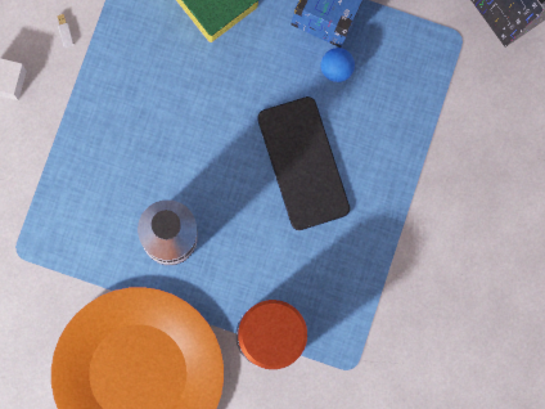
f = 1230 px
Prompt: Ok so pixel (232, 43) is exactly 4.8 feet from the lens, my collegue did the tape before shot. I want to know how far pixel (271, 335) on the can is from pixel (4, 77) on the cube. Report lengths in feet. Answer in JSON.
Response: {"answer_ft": 1.4}

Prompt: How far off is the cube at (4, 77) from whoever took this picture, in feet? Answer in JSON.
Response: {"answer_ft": 4.6}

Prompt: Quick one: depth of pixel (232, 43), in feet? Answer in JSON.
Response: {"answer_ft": 4.8}

